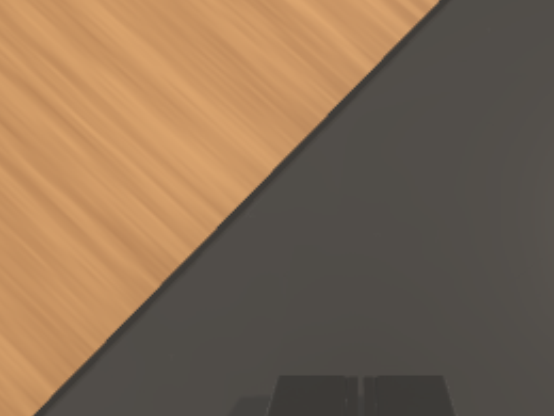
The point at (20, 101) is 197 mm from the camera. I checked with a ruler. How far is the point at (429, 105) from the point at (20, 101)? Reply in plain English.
83 mm
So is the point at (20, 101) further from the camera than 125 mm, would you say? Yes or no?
yes
